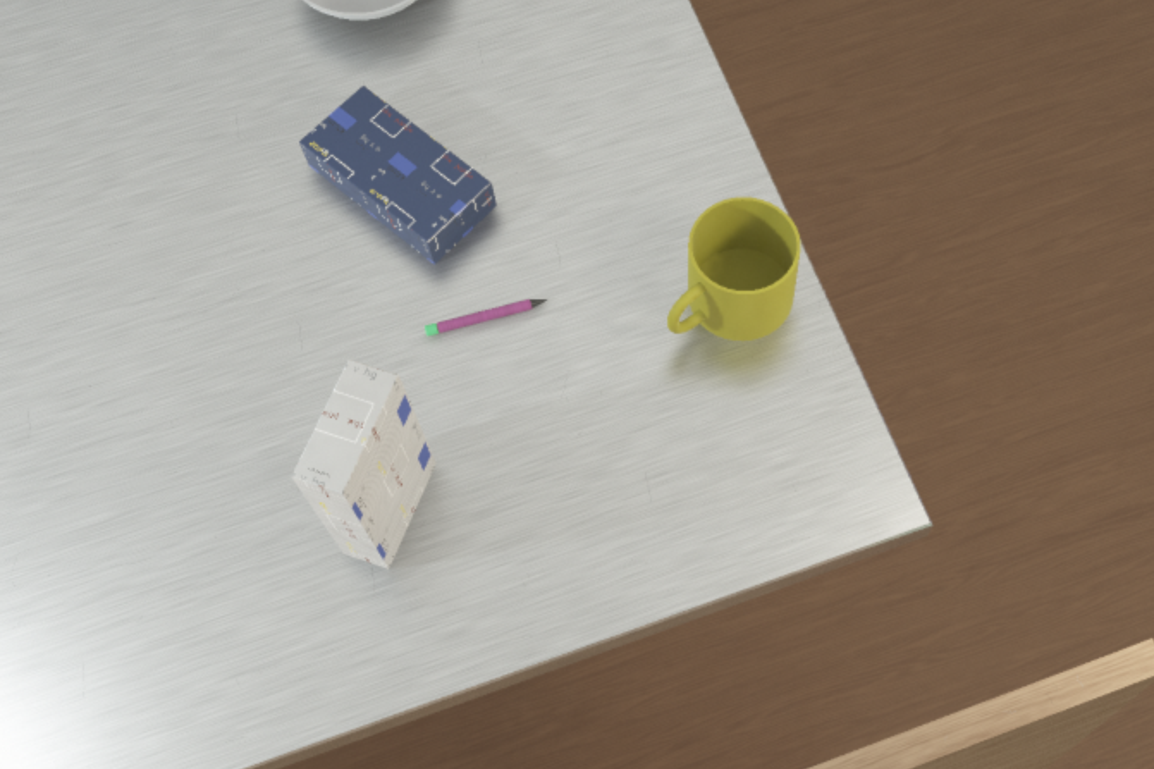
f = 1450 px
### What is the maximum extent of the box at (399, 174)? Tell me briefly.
0.16 m.

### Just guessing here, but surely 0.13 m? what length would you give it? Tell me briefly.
0.16 m end to end.

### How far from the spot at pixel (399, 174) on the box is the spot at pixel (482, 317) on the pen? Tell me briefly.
roughly 0.15 m

